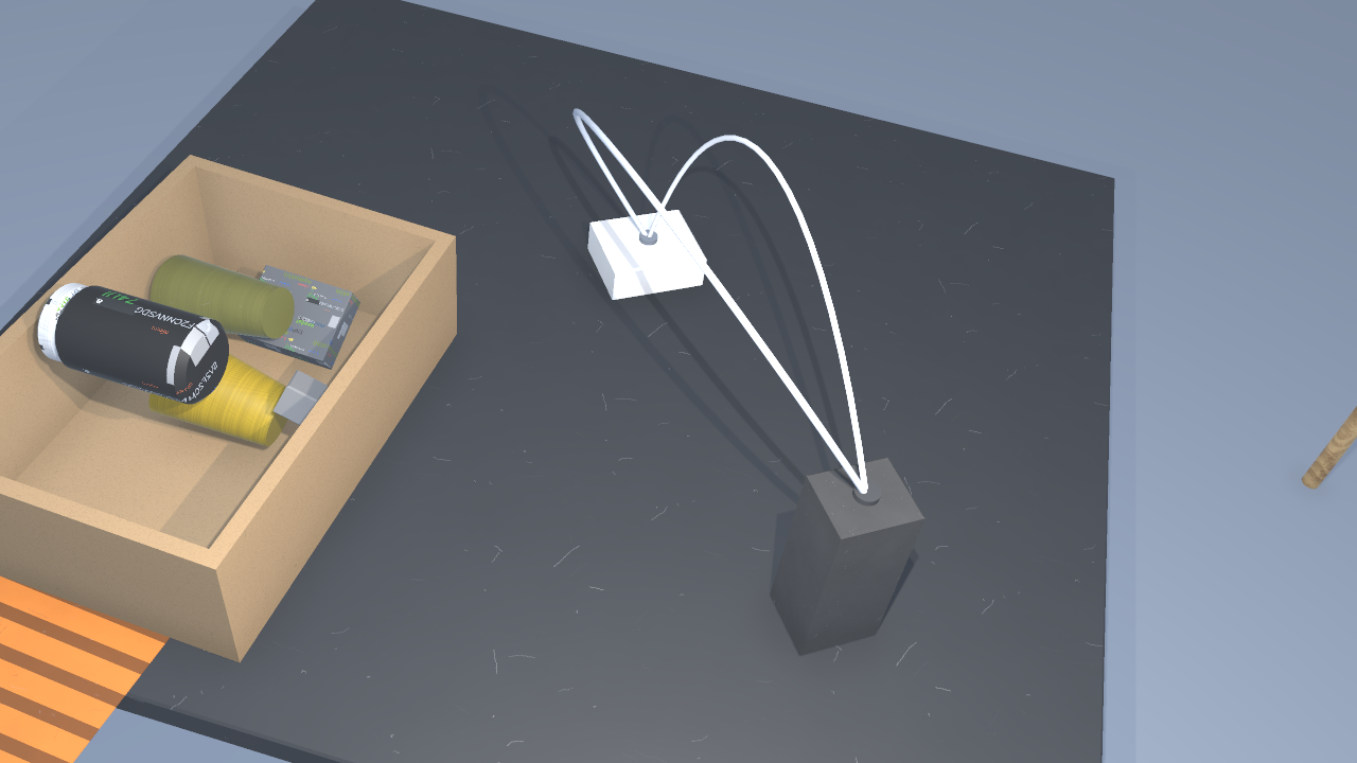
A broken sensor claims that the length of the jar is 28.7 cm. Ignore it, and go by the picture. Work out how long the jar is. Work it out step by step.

Depth ≈ 96.3 cm
Edge pixels: (42, 313), (225, 369)
Size in the image = √((225 − 42)² + (369 − 313)²) = 191 px
Focal length ≈ 1250 px
Actual size = depth × size in the image / focal length = 96.3 × 191 / 1250 = 14.7 cm
